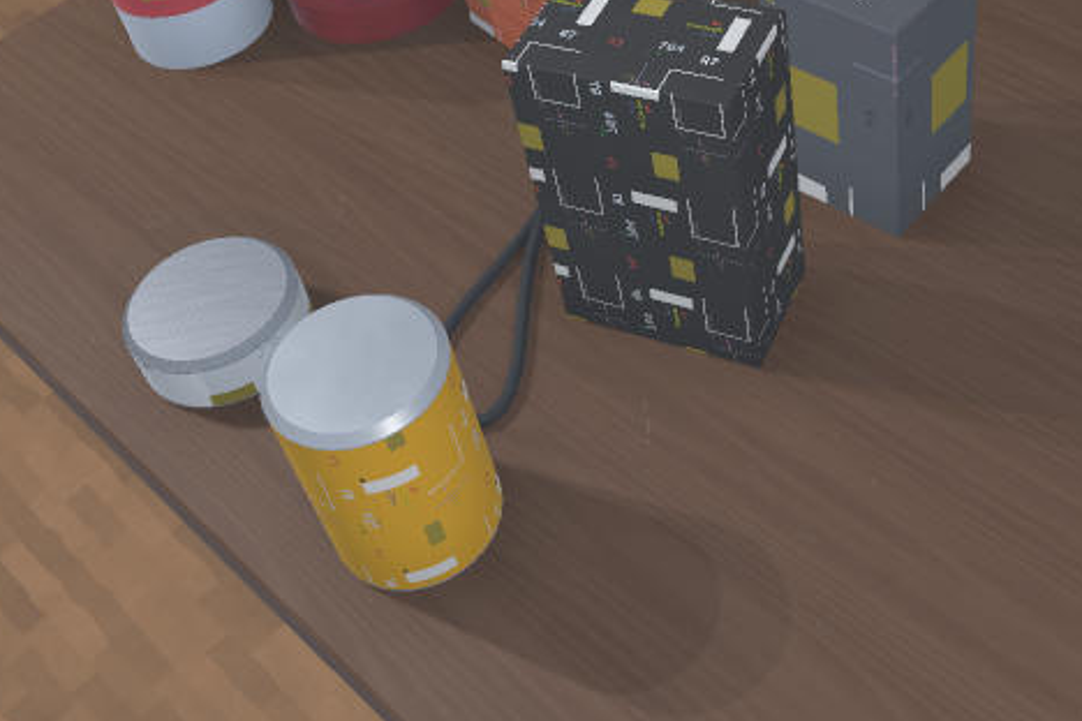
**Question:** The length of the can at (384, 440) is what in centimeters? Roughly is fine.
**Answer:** 13 cm.

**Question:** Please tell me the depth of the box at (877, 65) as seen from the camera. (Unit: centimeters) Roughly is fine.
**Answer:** It's roughly 63 cm from the lens.

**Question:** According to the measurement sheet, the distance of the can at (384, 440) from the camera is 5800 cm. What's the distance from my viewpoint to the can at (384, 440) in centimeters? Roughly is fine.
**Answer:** 5800 cm can't be right. It looks like about 52 cm.

